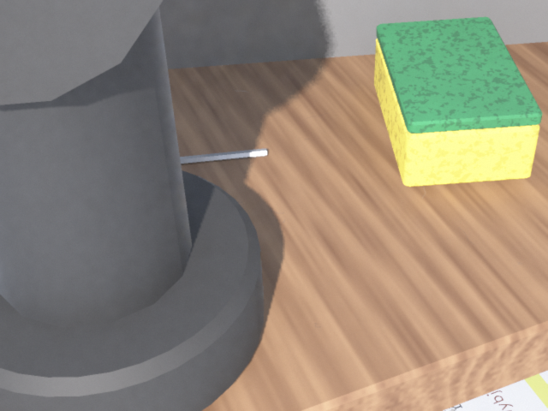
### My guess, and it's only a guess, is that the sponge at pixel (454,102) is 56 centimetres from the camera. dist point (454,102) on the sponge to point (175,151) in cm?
14.3 centimetres

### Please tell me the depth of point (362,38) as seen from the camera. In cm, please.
45.1 centimetres

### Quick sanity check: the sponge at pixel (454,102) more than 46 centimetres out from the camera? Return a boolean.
False

